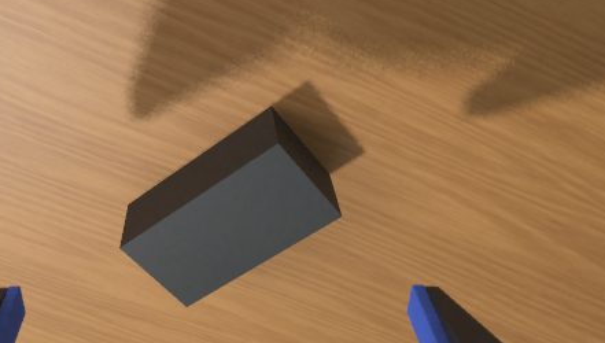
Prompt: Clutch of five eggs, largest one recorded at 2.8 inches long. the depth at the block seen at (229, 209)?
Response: Roughly 6.1 inches

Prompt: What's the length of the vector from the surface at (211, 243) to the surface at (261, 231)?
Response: Roughly 0.5 inches

